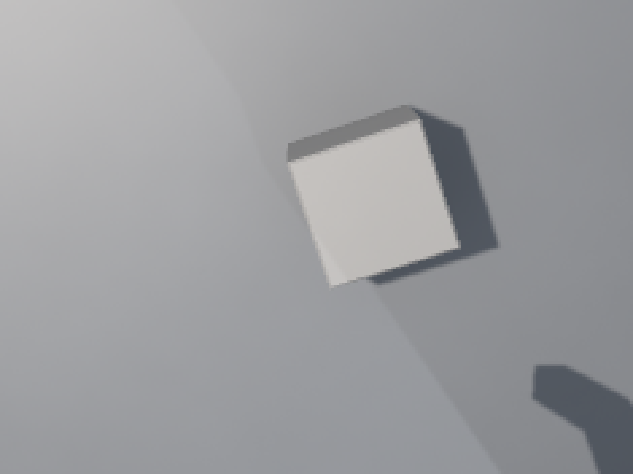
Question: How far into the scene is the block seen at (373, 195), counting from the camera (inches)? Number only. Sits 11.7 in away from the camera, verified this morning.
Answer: 11.7

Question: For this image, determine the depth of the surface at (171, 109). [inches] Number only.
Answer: 13.1

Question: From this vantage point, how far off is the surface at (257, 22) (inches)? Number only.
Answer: 12.8

